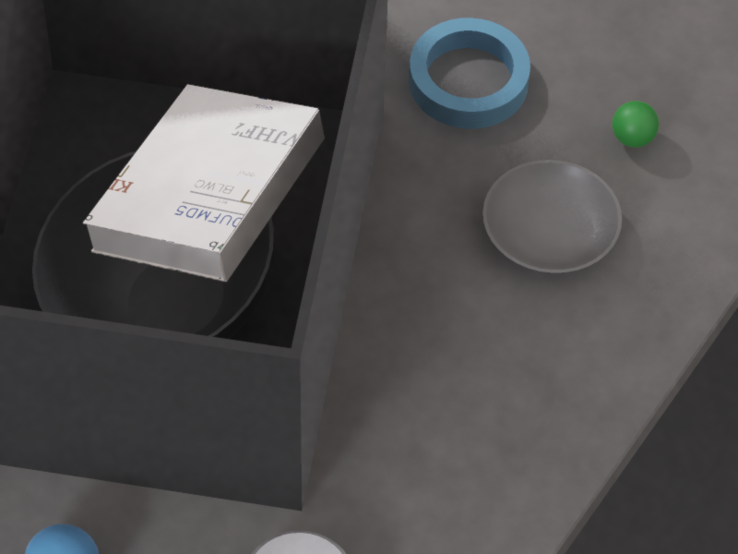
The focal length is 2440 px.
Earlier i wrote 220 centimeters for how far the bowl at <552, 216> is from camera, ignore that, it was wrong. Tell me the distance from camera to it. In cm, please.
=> Close to 205 centimeters.
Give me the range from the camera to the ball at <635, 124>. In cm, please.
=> 207 centimeters from the camera.
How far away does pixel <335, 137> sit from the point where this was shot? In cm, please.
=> It's about 210 centimeters away.
